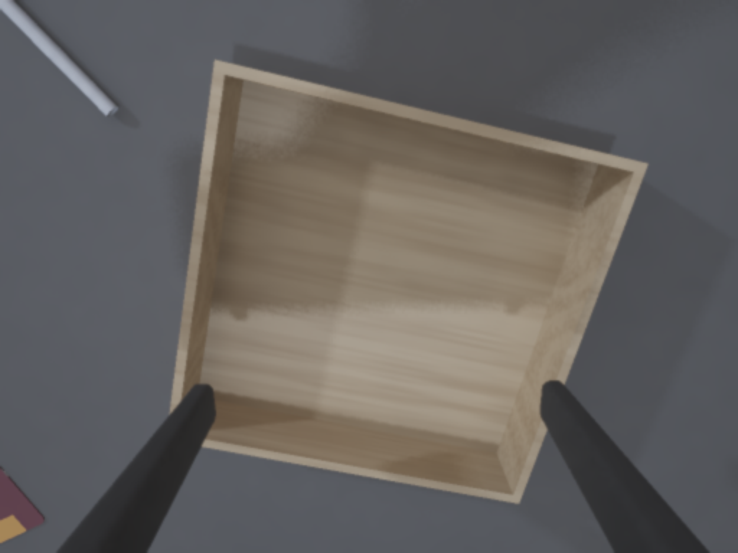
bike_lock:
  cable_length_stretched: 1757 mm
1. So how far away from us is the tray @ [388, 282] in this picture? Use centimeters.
Approx. 21.5 cm
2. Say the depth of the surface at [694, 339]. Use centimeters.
Approx. 22.8 cm
